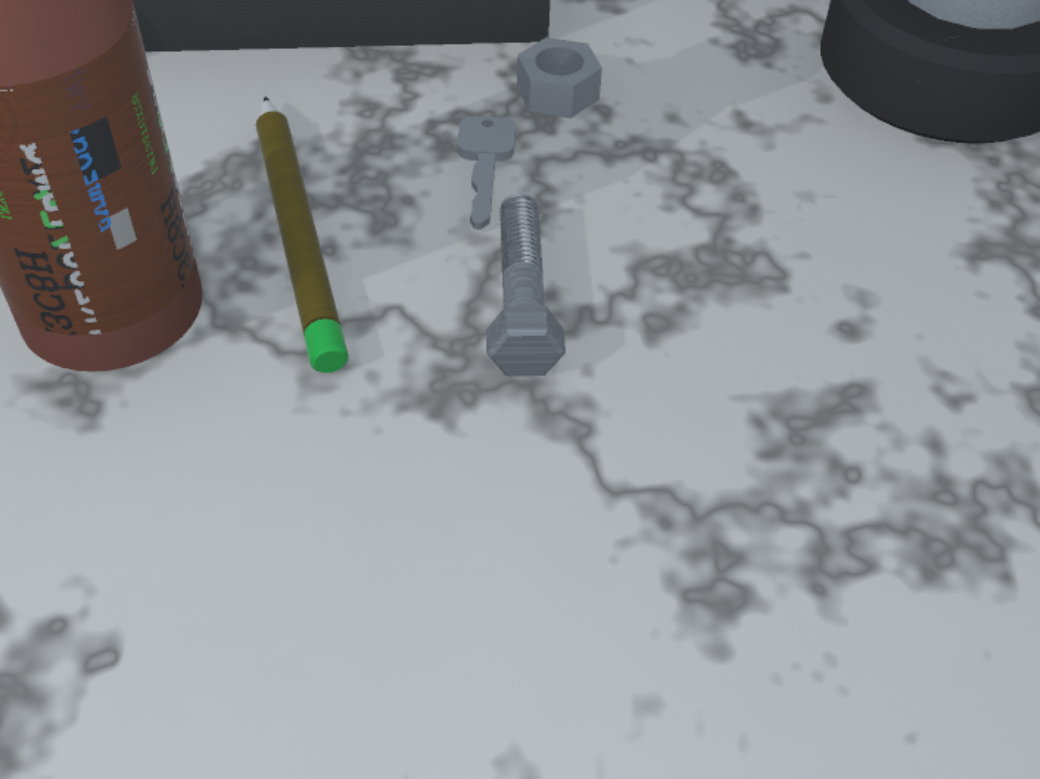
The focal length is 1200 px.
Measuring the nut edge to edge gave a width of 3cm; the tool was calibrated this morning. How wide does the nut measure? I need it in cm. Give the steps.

True span ~ 3.0 cm (as stated)
So the width is 3.0 cm.
